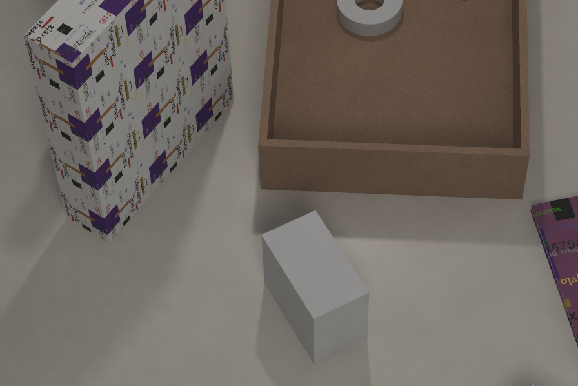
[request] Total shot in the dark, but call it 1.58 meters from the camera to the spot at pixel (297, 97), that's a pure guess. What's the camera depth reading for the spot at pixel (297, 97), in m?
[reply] 1.76 meters.
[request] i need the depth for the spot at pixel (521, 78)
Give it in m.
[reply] 1.67 meters.
